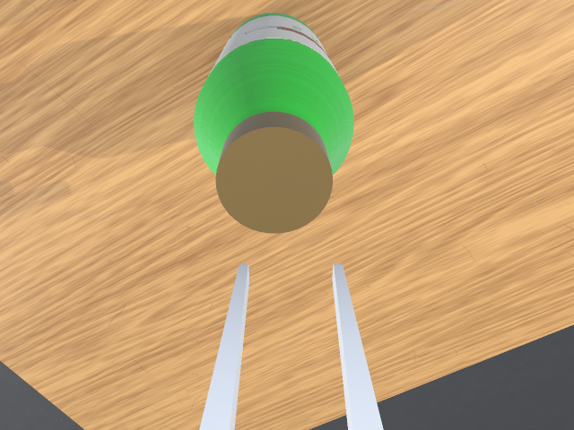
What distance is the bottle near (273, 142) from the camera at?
11.5 cm.

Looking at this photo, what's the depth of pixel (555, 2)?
23.5 cm.

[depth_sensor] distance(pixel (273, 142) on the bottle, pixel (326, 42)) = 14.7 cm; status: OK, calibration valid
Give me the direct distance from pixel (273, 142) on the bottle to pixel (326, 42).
14.7 cm.

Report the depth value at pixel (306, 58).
14.5 cm.

